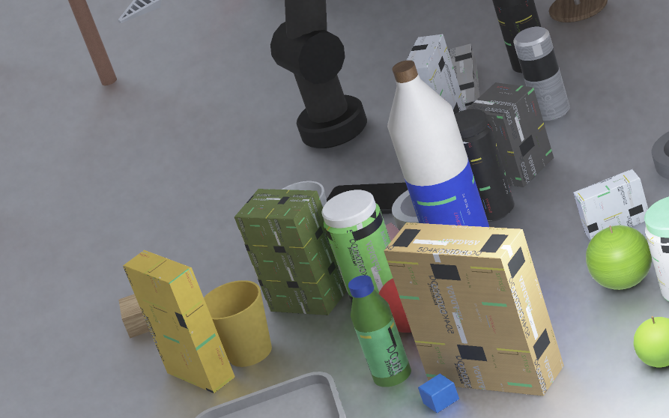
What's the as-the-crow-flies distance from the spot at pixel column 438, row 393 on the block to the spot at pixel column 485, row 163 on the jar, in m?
about 0.42m
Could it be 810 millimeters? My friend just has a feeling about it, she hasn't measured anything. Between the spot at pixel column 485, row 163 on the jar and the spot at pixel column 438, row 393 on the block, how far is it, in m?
about 0.42m
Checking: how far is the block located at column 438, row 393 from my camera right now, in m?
about 2.76m
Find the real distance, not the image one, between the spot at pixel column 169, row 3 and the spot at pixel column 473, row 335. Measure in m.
about 1.5m
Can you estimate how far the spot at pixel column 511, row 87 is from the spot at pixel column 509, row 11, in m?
about 0.26m
